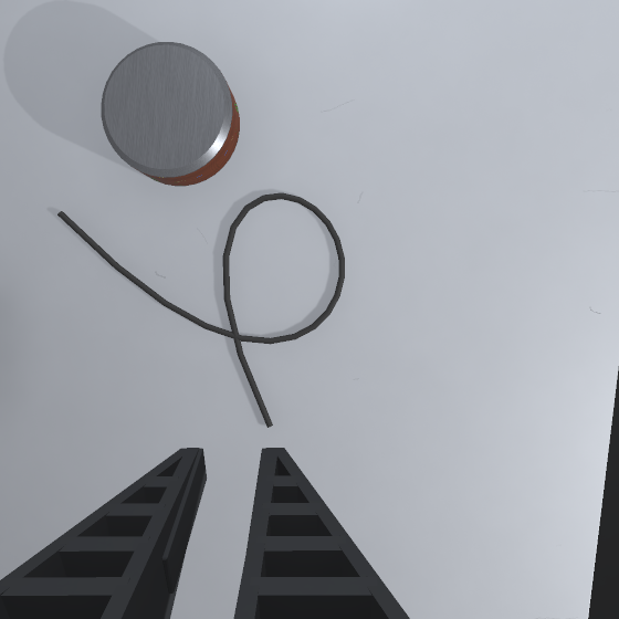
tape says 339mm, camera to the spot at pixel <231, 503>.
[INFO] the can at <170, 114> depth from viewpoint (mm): 291
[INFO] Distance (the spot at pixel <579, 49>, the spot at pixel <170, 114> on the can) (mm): 278
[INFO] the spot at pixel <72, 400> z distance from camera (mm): 339
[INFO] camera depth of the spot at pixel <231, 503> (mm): 339
